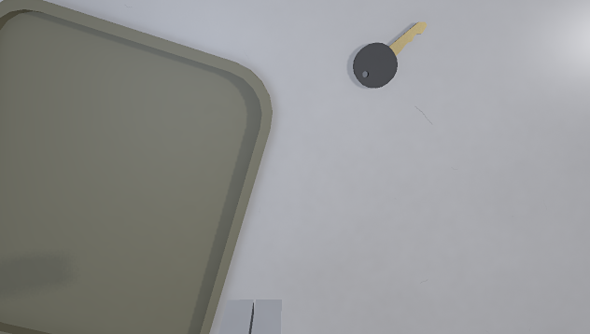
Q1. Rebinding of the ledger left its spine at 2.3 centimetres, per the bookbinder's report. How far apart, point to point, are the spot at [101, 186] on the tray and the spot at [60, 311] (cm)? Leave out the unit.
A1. 10.1

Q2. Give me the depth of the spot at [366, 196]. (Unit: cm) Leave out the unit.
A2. 26.8

